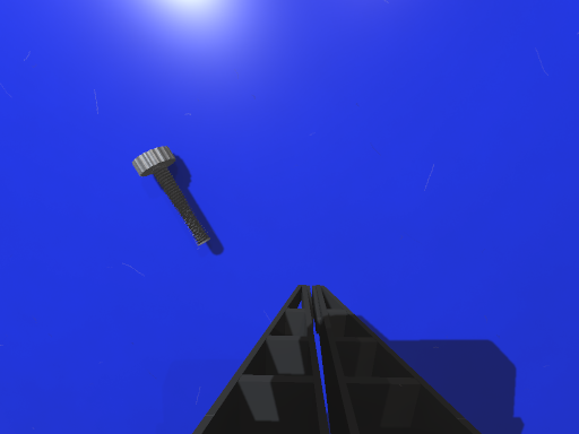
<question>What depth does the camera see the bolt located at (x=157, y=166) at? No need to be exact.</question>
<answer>Approx. 14 centimeters</answer>
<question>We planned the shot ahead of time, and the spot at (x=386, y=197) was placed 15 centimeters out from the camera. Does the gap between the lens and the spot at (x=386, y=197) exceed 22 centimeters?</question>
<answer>No</answer>
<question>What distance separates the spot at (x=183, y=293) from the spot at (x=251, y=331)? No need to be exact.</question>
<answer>Approx. 5 centimeters</answer>
